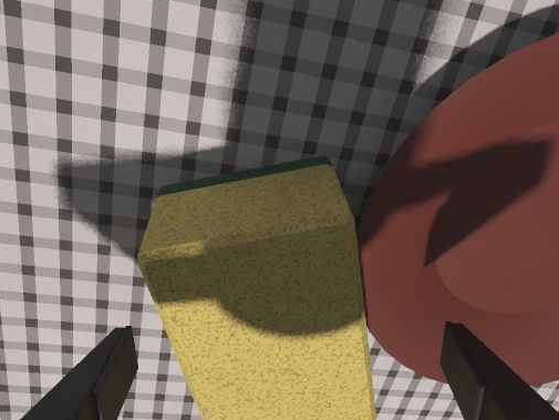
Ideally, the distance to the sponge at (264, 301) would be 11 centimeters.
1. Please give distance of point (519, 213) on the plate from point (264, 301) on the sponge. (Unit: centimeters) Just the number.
10.3
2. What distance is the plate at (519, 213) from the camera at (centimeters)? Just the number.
16.8
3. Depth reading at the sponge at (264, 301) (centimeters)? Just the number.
13.2
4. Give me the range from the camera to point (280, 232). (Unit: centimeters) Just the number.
12.1
